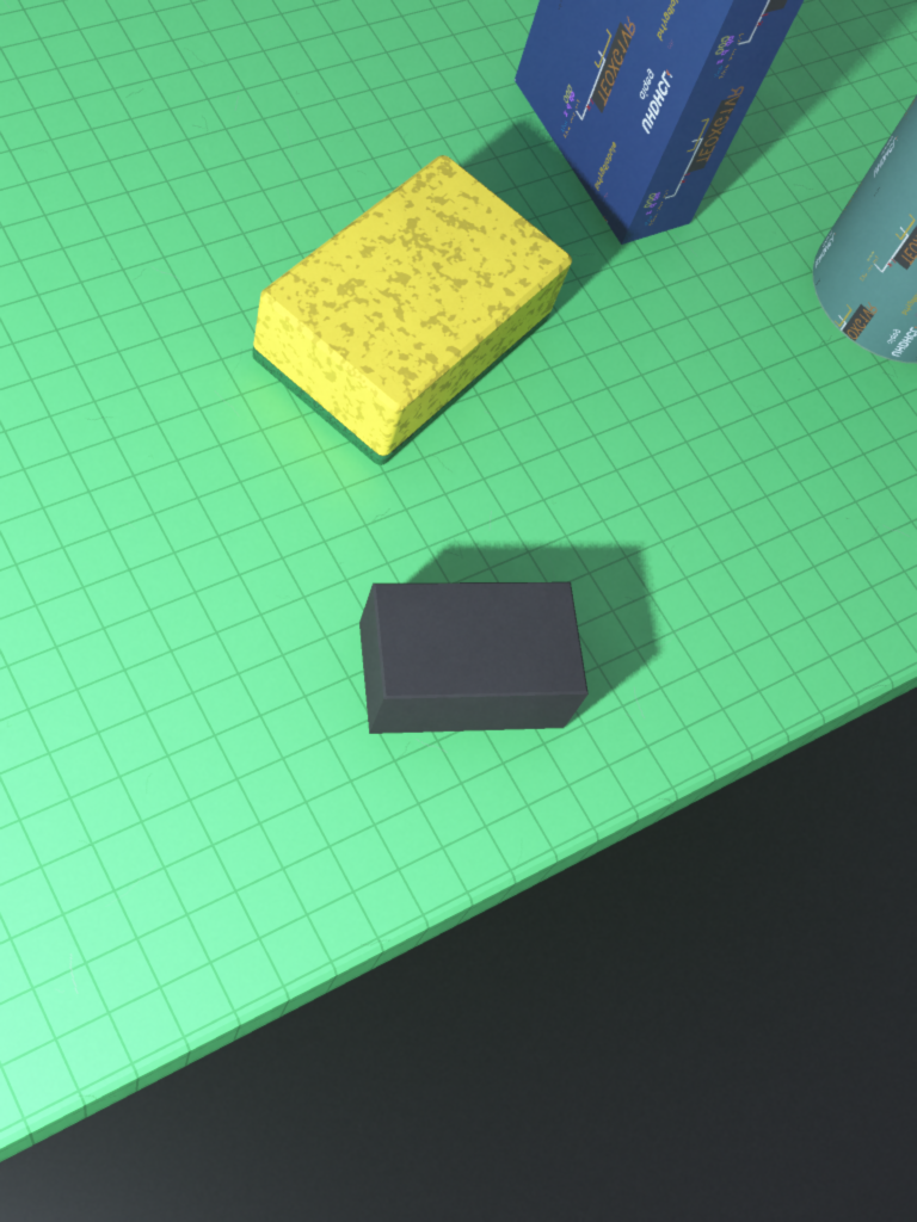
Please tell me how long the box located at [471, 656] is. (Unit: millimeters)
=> 74 mm
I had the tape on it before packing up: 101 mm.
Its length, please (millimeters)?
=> 101 mm
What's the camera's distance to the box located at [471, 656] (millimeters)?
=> 692 mm
